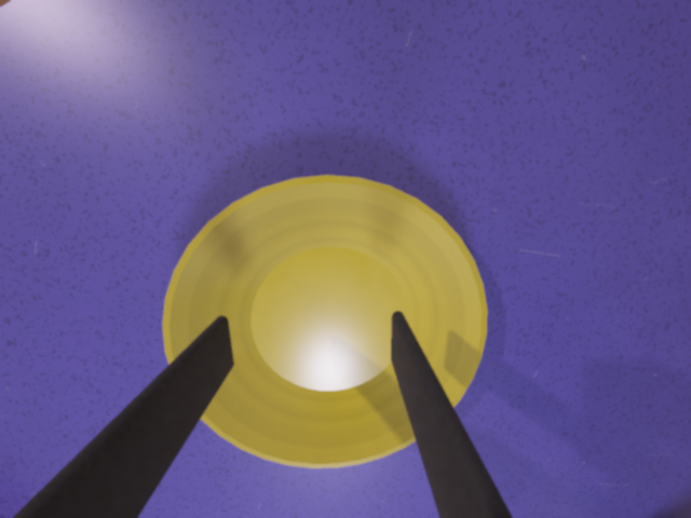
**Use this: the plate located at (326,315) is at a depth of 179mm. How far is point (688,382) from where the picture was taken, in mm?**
223

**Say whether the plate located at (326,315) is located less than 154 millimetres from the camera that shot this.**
no

